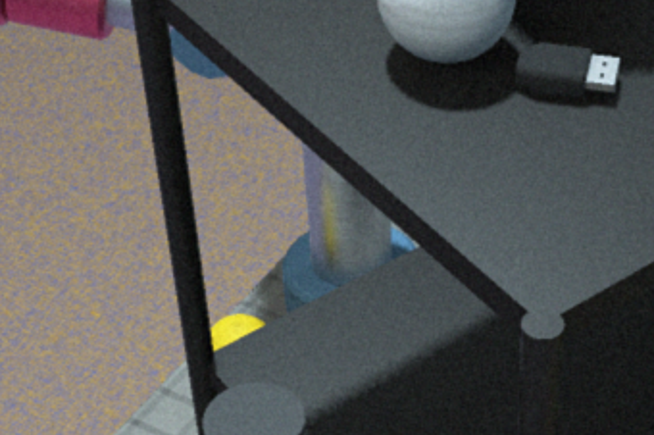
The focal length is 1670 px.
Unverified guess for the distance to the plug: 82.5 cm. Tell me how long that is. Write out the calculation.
Depth ≈ 51.1 cm
Opposite edges: (518, 65), (616, 77)
Apparent size = √((616 − 518)² + (77 − 65)²) = 99 px
True size = depth × apparent size ÷ focal length = 51.1 × 99 ÷ 1670 = 3.0 cm
